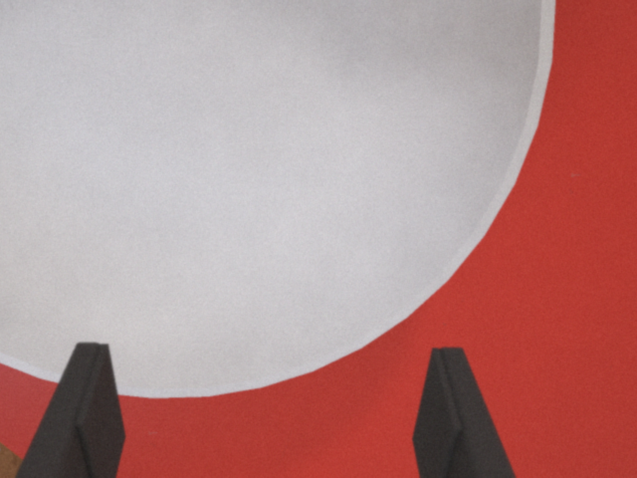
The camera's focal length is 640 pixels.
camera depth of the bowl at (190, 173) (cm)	17.6
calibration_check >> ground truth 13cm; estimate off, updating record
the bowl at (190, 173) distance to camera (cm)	13
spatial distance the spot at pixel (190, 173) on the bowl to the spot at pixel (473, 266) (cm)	7
